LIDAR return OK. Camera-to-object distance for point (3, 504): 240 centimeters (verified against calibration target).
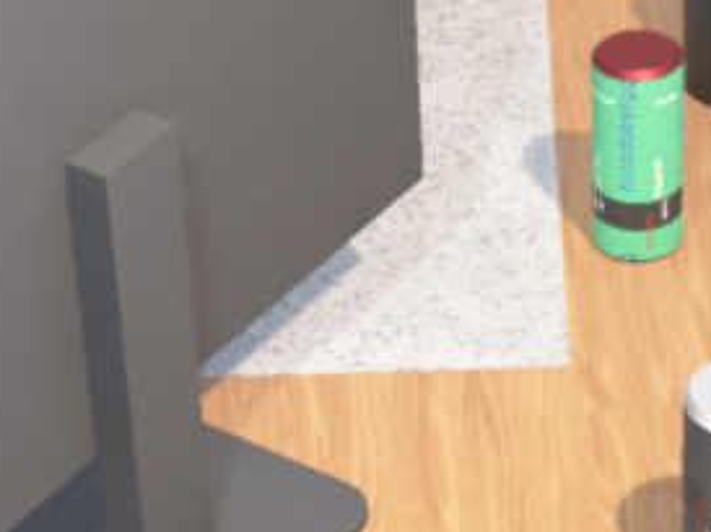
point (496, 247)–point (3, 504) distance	60 centimeters
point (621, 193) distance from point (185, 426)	48 centimeters
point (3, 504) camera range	240 centimeters
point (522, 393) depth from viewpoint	271 centimeters
